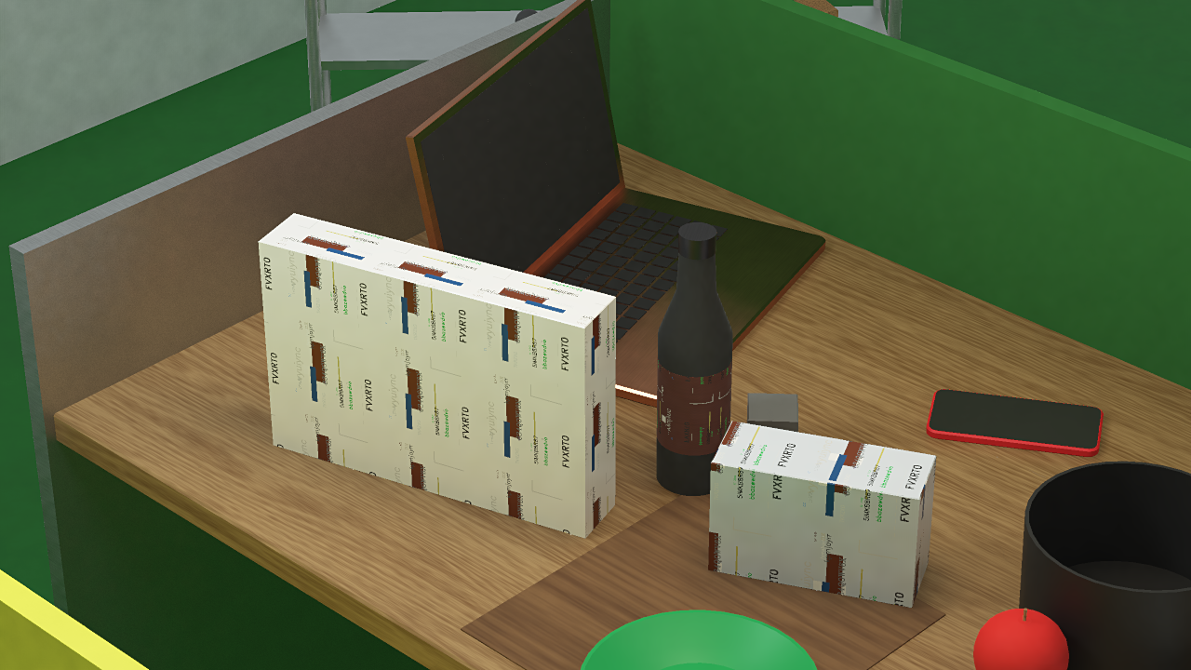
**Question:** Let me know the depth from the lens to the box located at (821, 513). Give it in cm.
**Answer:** 213 cm.

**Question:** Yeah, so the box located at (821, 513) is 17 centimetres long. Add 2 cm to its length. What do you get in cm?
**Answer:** 19 cm.

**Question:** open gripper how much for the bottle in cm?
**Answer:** 6 cm.

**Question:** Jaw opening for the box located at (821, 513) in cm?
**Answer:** 12 cm.

